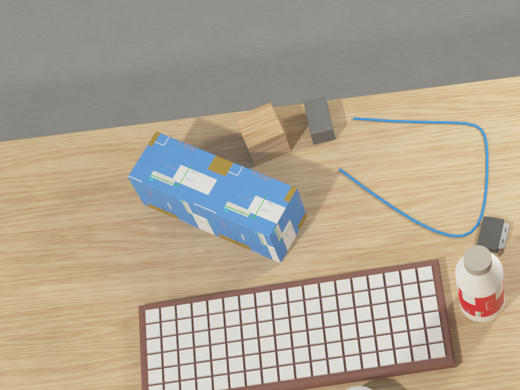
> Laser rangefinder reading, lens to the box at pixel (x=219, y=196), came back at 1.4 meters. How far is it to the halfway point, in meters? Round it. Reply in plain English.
That would be 0.7 meters.
